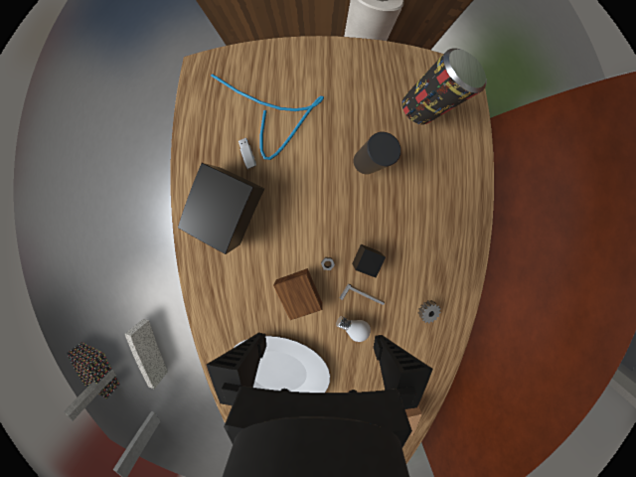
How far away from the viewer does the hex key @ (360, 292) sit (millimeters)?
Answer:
around 318 millimeters
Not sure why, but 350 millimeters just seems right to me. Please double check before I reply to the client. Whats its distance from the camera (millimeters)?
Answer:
around 318 millimeters
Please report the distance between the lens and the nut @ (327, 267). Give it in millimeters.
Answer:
around 310 millimeters
